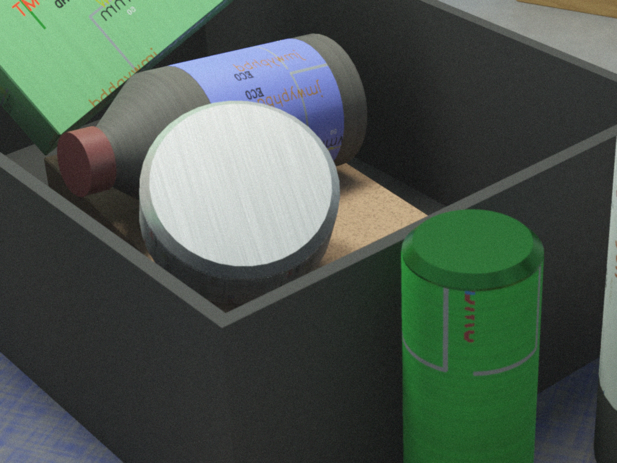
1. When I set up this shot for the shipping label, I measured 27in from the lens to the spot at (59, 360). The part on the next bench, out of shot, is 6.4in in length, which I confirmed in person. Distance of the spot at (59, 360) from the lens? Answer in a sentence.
The spot at (59, 360) sits 27in from the camera.
